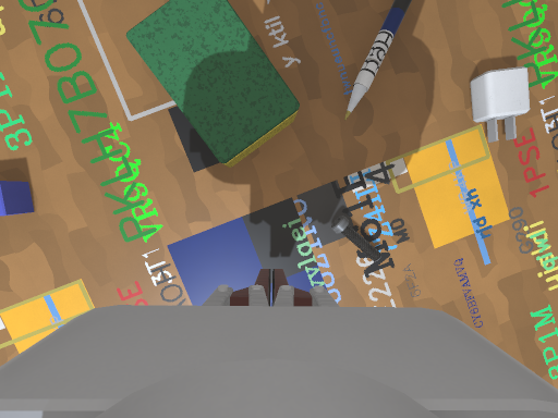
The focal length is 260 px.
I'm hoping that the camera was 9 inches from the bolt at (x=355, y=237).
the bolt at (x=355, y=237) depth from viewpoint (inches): 7.1
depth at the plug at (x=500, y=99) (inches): 6.6
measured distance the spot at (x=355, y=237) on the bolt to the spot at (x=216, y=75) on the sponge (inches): 5.2
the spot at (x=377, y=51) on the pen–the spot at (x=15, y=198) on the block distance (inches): 9.7
